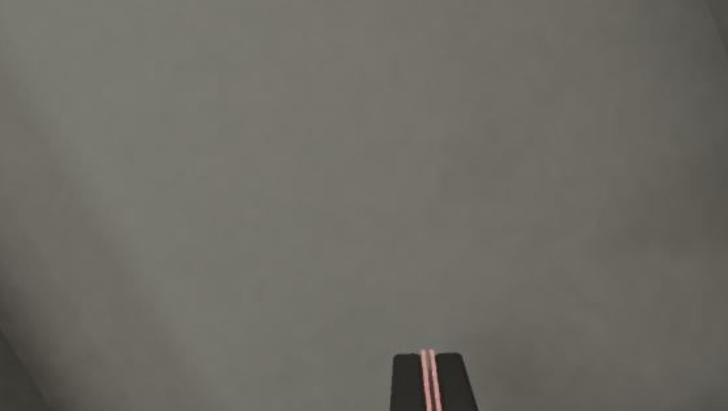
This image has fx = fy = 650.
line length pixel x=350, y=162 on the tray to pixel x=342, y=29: 29mm
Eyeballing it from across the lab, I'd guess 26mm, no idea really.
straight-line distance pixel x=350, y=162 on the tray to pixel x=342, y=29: 29mm
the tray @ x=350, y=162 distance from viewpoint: 145mm
